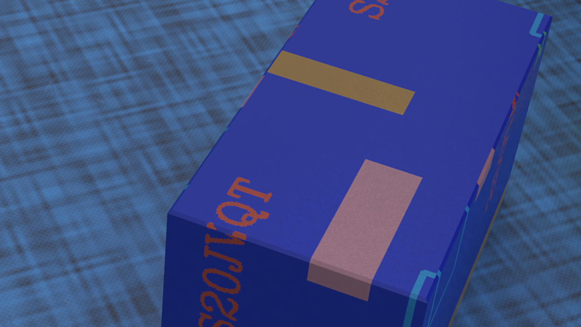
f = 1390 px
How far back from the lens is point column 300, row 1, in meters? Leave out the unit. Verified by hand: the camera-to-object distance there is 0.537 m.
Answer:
0.537
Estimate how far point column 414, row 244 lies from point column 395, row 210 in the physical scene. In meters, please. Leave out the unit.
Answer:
0.012
